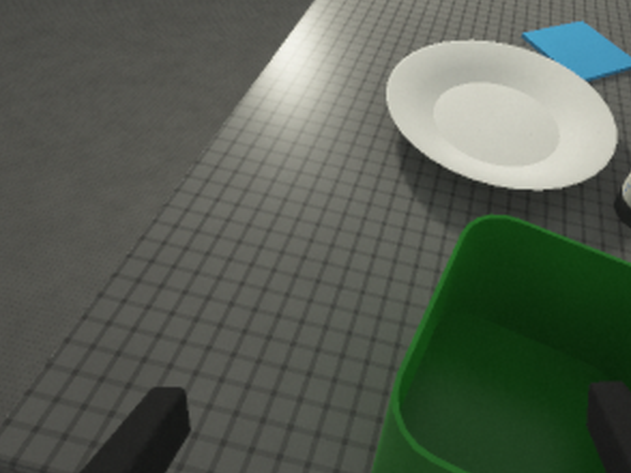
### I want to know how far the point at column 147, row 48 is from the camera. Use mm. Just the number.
1969

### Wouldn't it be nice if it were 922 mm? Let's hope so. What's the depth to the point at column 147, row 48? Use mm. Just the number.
1969

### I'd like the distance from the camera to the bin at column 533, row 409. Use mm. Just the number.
267

